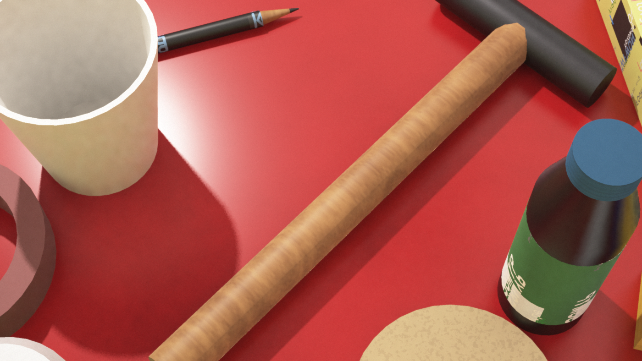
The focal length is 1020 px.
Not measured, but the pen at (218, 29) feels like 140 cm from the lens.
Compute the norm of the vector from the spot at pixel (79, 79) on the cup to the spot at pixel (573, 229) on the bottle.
roughly 28.5 cm
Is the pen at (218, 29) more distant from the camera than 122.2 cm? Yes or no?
no
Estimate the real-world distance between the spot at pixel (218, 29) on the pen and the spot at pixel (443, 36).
roughly 13.1 cm
